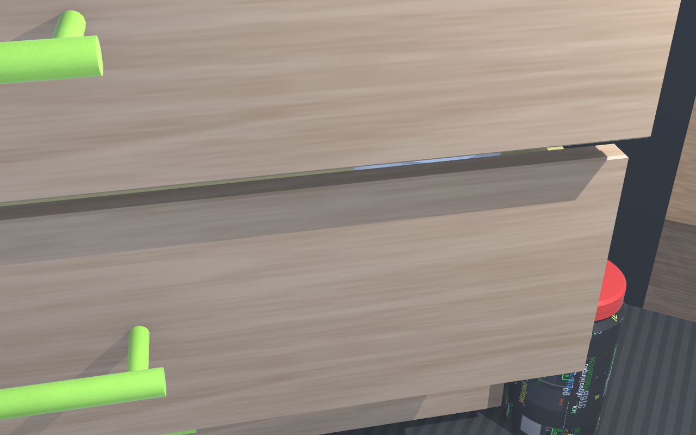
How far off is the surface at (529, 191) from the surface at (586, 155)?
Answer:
About 2.8 cm apart.
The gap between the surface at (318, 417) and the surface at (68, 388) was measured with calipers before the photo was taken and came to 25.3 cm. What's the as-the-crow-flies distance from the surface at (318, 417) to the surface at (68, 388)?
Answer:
I get 25.3 cm.
